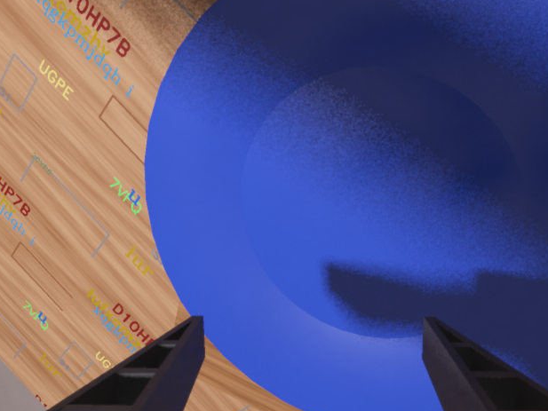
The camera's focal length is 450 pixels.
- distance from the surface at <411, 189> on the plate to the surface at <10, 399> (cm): 195.2
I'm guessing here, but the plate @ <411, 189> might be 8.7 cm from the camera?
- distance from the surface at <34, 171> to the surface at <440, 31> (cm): 28
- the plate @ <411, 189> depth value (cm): 22.2
